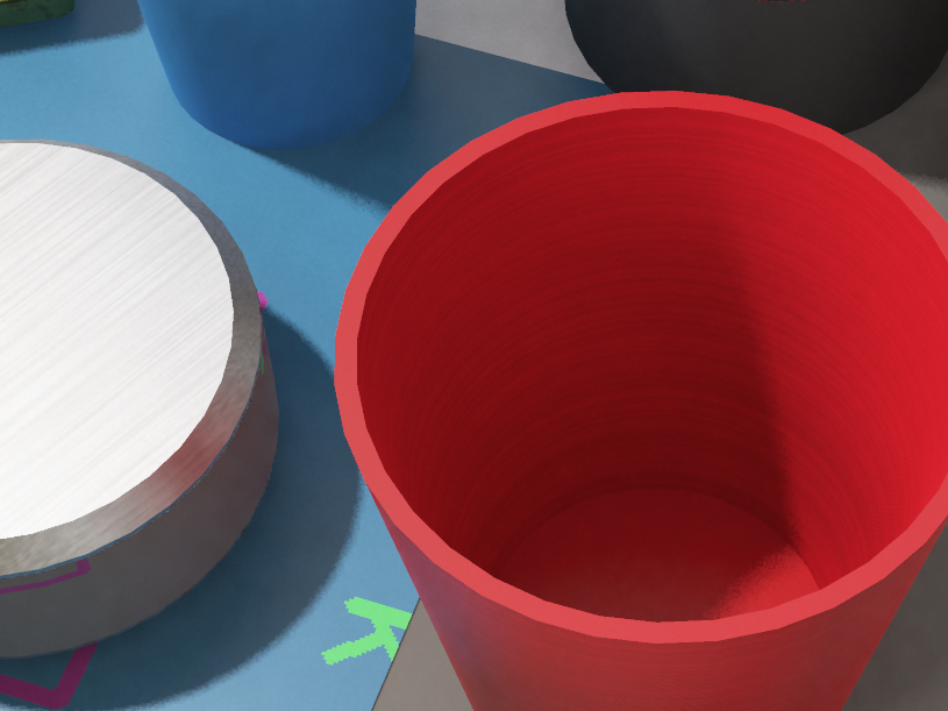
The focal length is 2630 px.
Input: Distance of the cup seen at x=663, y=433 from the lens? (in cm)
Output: 43.1 cm
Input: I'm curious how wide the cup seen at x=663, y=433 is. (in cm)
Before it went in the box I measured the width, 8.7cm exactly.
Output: 8.7 cm
